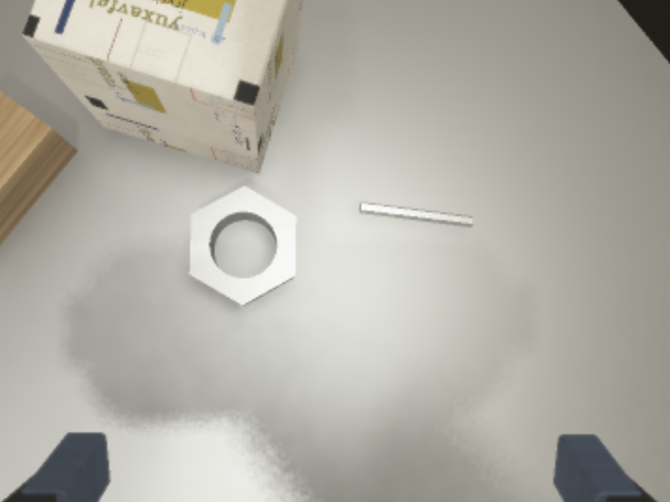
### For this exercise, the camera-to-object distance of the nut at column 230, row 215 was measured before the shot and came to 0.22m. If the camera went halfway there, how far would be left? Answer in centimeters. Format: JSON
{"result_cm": 11}

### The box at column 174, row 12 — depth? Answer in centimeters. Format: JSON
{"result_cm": 16.2}

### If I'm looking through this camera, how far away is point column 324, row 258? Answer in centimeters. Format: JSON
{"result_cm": 24}

